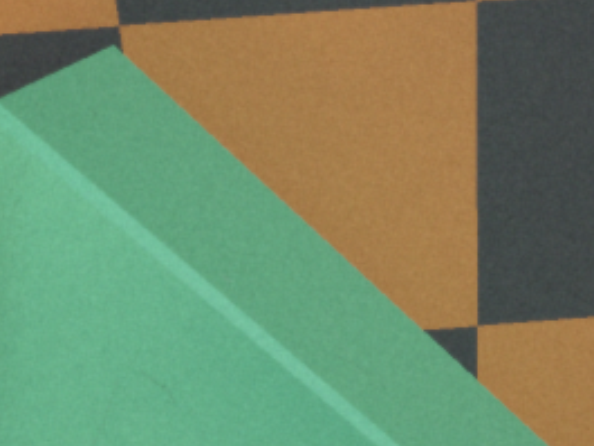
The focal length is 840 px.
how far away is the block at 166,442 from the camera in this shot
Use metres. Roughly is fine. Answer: 0.06m
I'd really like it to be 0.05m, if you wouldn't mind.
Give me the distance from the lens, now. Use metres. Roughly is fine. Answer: 0.06m
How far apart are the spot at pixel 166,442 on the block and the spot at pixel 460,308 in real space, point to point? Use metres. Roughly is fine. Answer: 0.05m
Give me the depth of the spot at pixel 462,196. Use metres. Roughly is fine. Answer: 0.09m
